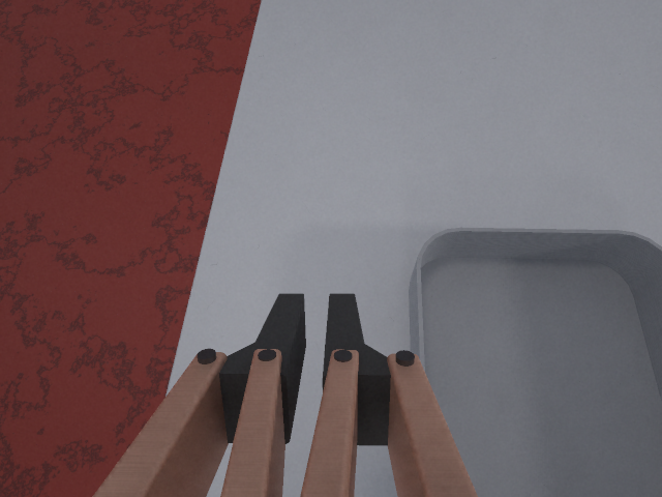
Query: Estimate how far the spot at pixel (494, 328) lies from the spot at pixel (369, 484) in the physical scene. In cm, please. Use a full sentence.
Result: A straight line from the spot at pixel (369, 484) to the spot at pixel (494, 328) would be 18 centimetres long.
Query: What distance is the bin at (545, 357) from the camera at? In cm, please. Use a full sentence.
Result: The bin at (545, 357) has a depth from the camera of 37.4 centimetres.
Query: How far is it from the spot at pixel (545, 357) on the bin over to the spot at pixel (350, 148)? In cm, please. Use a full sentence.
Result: The Euclidean distance from the spot at pixel (545, 357) on the bin to the spot at pixel (350, 148) measures 30.6 centimetres.
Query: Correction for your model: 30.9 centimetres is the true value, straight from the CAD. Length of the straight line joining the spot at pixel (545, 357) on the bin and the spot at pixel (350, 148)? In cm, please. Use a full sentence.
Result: A string stretched from the spot at pixel (545, 357) on the bin to the spot at pixel (350, 148) would measure 30.9 centimetres.
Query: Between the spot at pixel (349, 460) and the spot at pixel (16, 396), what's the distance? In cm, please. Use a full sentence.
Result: As the crow flies, the spot at pixel (349, 460) to the spot at pixel (16, 396) is 162.2 centimetres.
